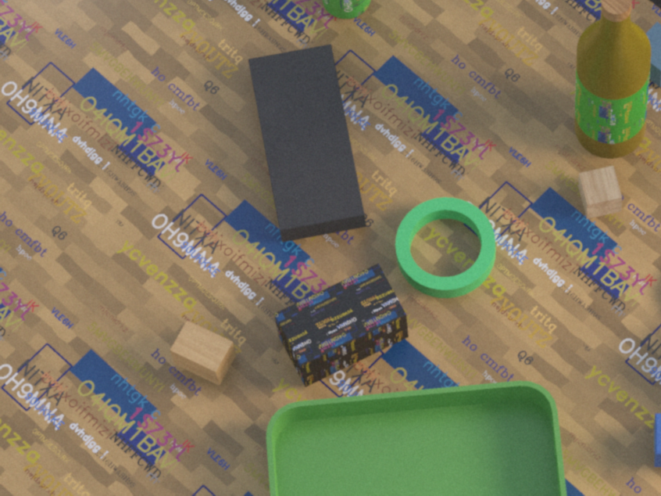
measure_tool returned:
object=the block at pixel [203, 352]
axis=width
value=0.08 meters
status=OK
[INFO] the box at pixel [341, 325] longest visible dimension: 0.16 meters.
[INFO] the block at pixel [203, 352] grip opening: 0.08 meters.
